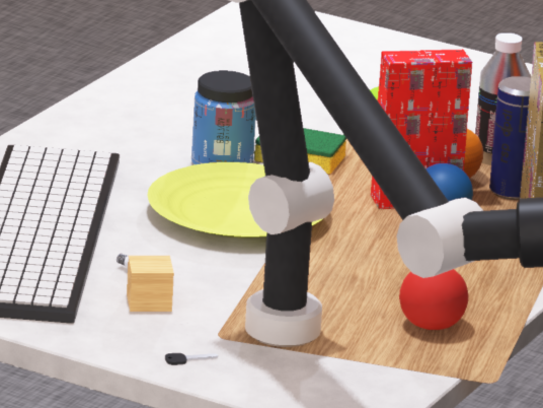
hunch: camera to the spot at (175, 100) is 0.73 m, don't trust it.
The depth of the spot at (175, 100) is 4.34 m.
